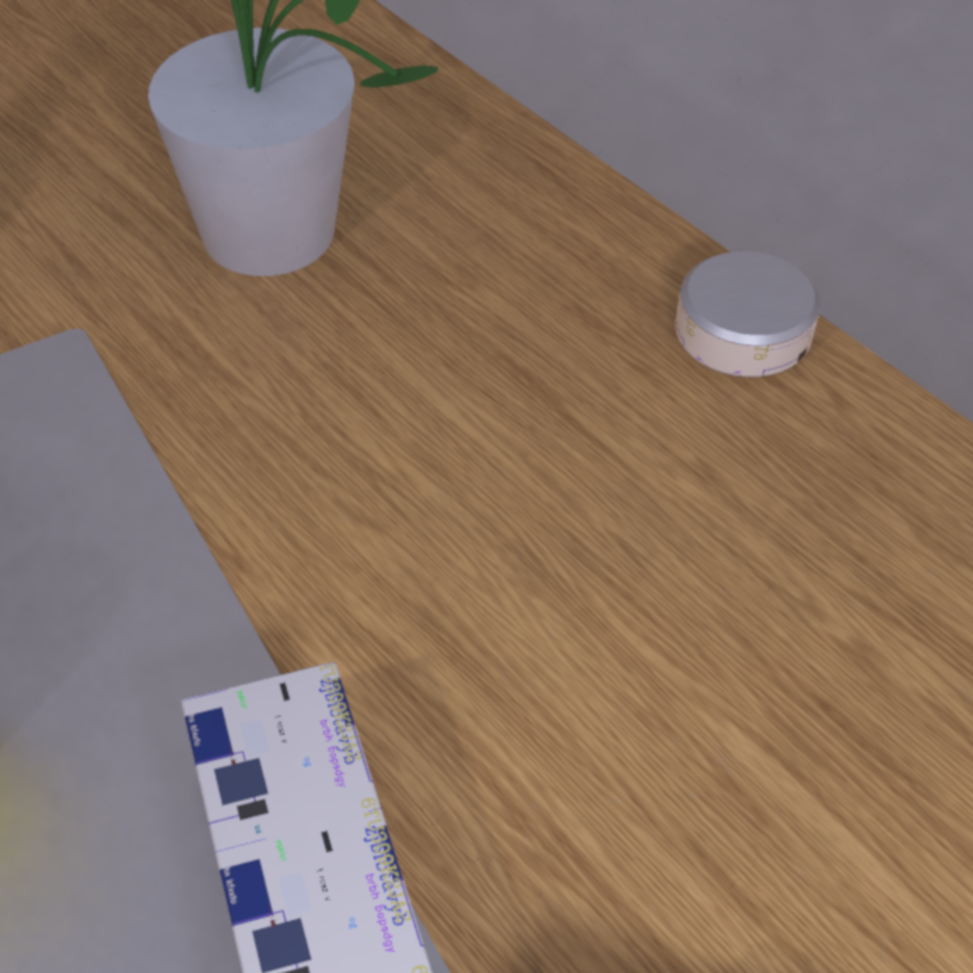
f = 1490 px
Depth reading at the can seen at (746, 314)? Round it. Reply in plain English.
Seen from the camera, the can seen at (746, 314) lies at a depth of 0.91 m.

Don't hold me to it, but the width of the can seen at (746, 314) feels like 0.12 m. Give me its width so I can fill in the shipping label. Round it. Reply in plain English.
The width across the can seen at (746, 314) works out to 0.08 m.

